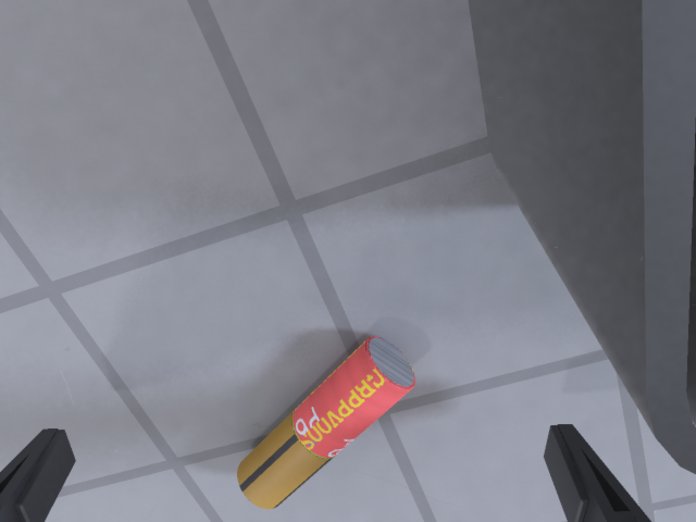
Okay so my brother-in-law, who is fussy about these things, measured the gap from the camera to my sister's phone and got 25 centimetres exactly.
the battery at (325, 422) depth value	12.4 centimetres
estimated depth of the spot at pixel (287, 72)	10.2 centimetres
